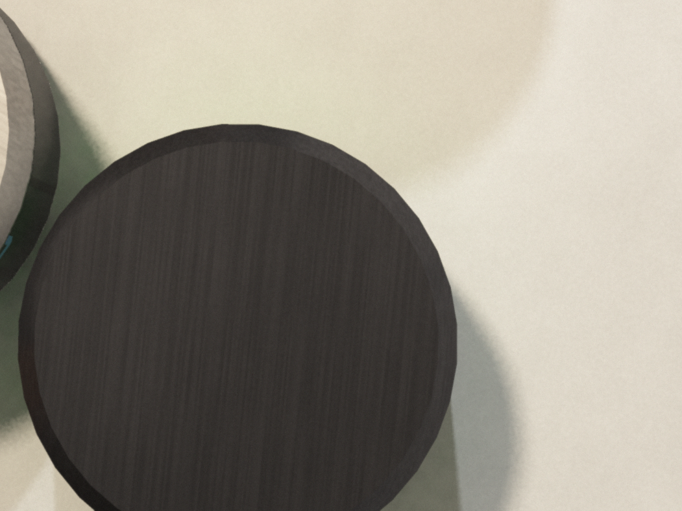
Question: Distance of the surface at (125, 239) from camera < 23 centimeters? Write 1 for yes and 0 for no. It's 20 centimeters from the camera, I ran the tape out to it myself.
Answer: 1.

